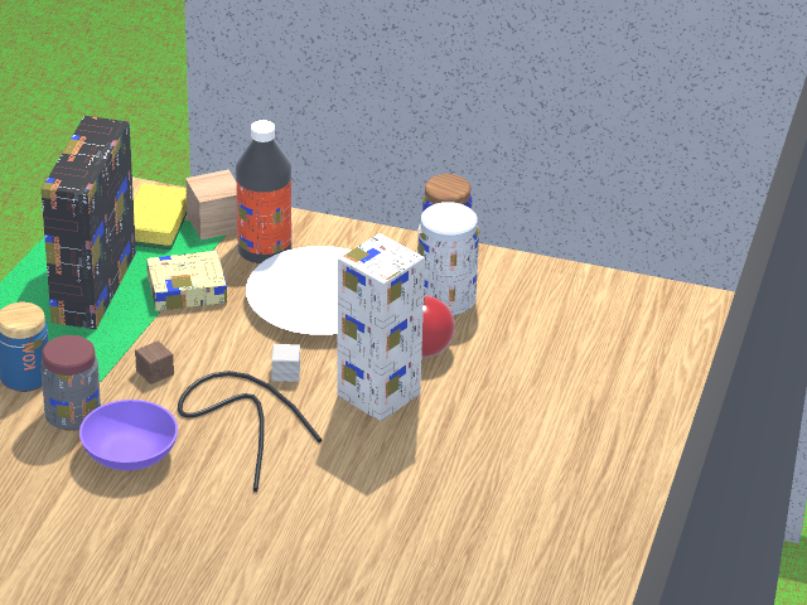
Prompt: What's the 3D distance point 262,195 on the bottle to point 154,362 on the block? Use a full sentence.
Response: The 3D distance between point 262,195 on the bottle and point 154,362 on the block comes to 0.28 metres.

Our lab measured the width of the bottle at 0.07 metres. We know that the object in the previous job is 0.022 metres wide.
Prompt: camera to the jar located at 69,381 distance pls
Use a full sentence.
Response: The distance between the lens and the jar located at 69,381 is 3.04 metres.

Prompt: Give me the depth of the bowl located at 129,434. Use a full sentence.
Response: Relative to the camera, the bowl located at 129,434 sits at a depth of 3.08 metres.

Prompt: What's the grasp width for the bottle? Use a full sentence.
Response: The span of the bottle from edge to edge is 0.07 metres.

